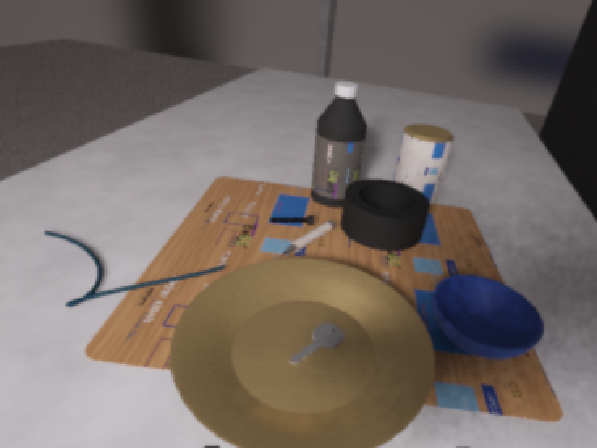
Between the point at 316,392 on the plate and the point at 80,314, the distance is 22.9 cm.
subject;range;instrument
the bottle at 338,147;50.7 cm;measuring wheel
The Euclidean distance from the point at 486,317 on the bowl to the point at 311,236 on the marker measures 20.4 cm.
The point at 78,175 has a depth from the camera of 58.3 cm.
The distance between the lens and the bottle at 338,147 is 50.7 cm.
